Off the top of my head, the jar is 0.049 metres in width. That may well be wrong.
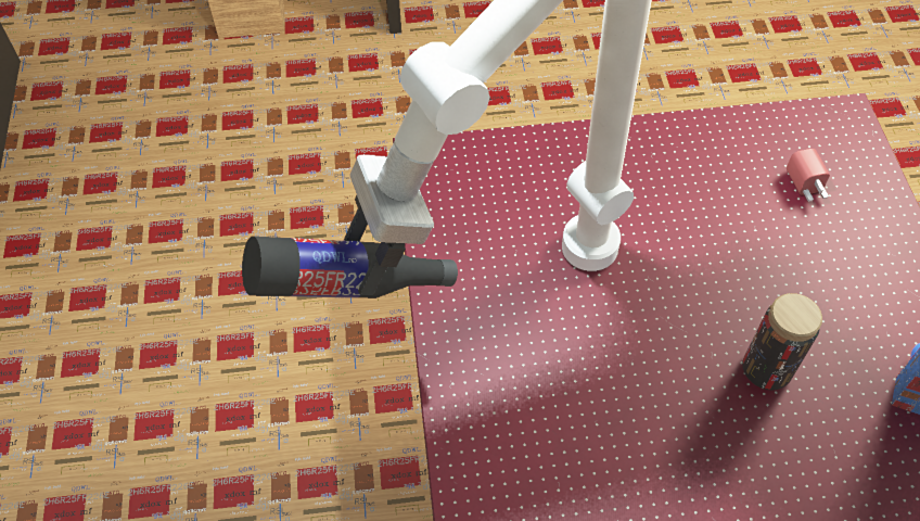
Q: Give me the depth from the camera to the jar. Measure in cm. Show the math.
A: True size ≈ 5.9 cm
Opposite edges: (757, 329), (806, 353)
Size in pixels = √((806 − 757)² + (353 − 329)²) = 55 px
Focal length ≈ 980 px
Distance from the camera = focal length × true size ÷ size in pixels = 980 × 5.9 ÷ 55 = 105.1 cm
